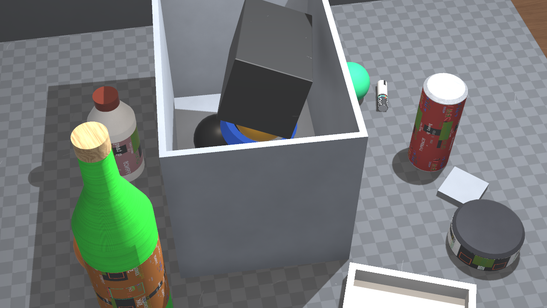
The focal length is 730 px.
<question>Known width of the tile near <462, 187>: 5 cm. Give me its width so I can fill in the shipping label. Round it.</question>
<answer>5 cm</answer>
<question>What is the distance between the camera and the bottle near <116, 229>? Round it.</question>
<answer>about 67 cm</answer>
